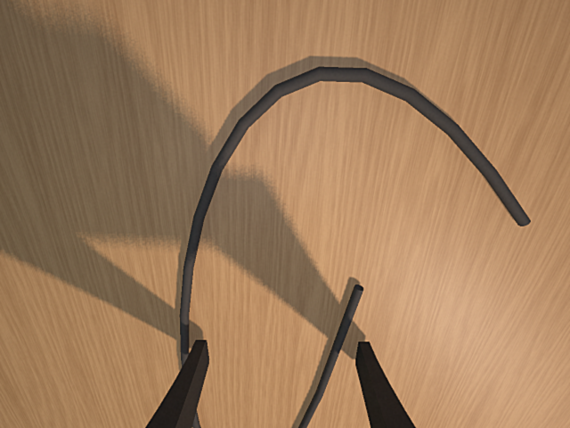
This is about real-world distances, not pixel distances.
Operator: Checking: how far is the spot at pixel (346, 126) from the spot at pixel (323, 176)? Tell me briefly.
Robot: Roughly 0.7 inches in a straight line.
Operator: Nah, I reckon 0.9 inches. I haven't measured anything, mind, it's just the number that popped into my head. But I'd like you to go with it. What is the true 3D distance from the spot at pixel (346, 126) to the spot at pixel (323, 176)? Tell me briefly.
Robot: Straight line: 0.7 inches.
